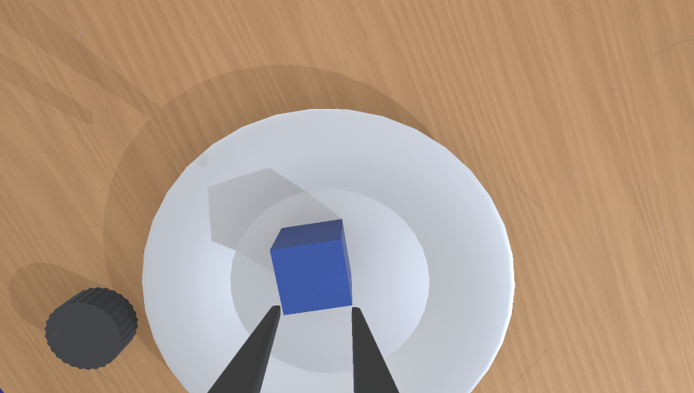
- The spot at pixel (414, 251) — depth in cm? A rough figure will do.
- approximately 24 cm
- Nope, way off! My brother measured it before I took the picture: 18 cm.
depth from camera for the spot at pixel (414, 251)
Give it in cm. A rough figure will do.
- 18 cm
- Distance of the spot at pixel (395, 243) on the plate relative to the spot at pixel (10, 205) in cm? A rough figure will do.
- approximately 18 cm
